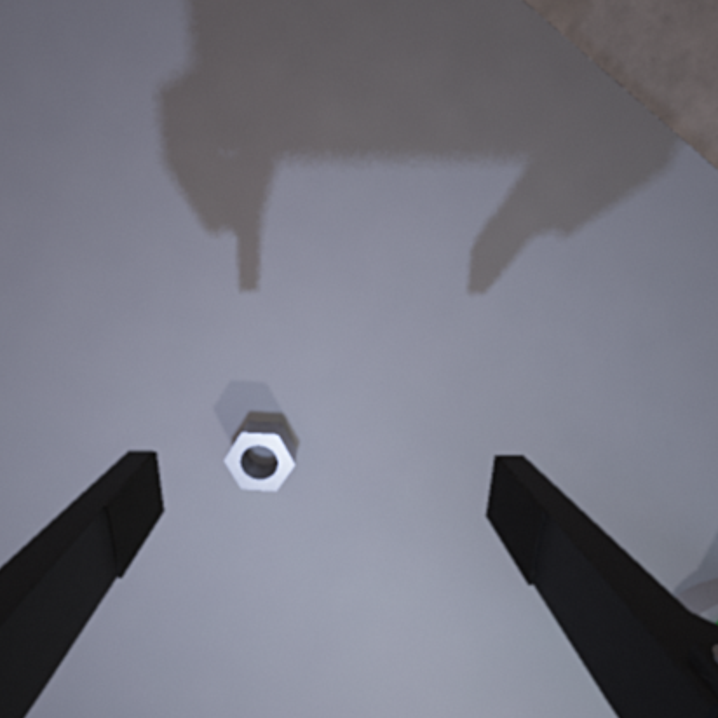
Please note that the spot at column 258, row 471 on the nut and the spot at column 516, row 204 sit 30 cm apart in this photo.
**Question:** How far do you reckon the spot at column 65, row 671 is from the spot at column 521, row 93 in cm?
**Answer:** I get 69.4 centimeters.

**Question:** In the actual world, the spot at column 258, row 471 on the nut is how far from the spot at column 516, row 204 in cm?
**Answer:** I'll go with the given 30 centimeters.

